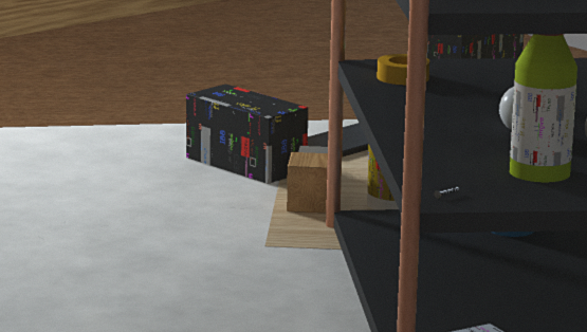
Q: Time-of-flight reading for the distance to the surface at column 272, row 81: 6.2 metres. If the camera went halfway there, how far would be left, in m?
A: 3.1 metres
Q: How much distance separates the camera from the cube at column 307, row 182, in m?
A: 2.48 metres
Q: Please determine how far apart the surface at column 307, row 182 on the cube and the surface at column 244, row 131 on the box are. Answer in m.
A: 0.16 metres
